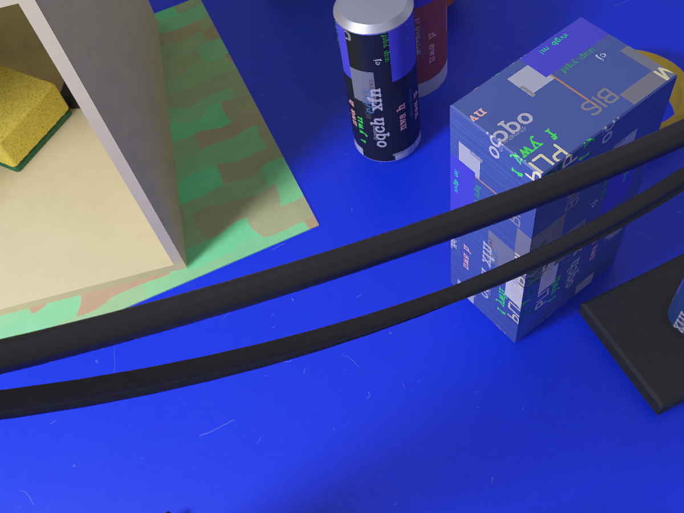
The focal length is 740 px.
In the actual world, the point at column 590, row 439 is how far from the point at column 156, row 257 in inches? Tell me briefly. Roughly 12.7 inches.
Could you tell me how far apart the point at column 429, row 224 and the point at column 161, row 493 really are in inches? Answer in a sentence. The distance is about 11.7 inches.
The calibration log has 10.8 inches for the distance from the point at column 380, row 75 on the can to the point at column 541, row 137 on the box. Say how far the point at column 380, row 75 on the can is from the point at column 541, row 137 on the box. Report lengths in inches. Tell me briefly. Straight line: 10.8 inches.
